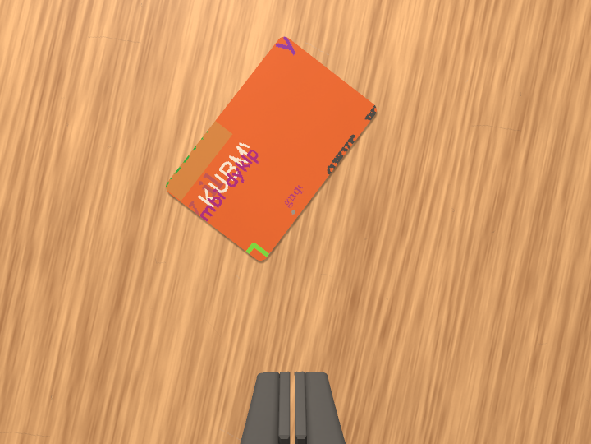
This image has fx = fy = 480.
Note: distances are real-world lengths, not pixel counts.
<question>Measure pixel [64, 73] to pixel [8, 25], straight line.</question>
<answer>~31 mm</answer>
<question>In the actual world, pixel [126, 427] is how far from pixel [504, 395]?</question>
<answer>~166 mm</answer>
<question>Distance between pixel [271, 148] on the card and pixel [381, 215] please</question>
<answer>~57 mm</answer>
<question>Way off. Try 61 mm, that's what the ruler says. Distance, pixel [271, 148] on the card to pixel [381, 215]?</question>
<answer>61 mm</answer>
